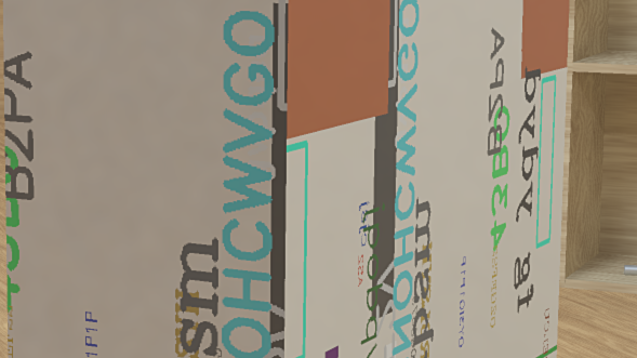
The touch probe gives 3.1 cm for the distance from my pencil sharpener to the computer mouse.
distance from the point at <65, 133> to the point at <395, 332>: 5.2 cm
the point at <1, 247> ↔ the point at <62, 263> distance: 219.8 cm
